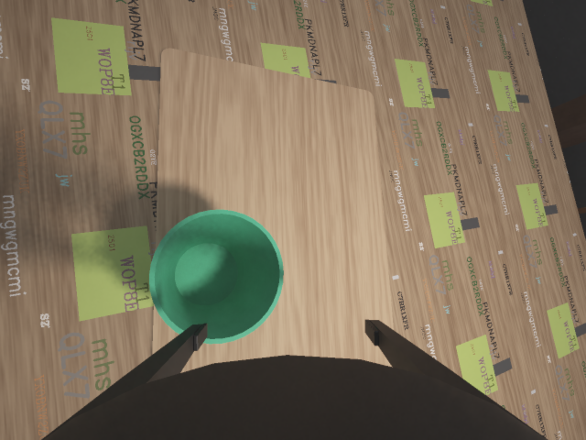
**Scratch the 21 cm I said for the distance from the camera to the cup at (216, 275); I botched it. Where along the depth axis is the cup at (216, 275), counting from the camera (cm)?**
28 cm

